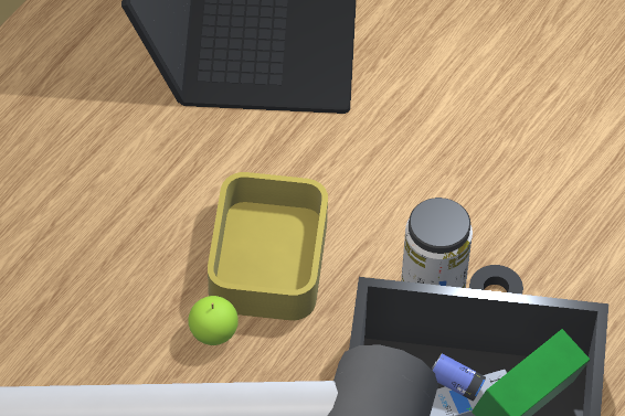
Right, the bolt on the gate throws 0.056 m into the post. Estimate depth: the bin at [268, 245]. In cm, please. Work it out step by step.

Actual size ≈ 14.1 cm
Edge pixels: (212, 238), (323, 253)
Size in pixels = √((323 − 212)² + (253 − 238)²) = 112 px
Focal length ≈ 2500 px
Distance = focal length × actual size / size in pixels = 2500 × 14.1 / 112 = 314.7 cm
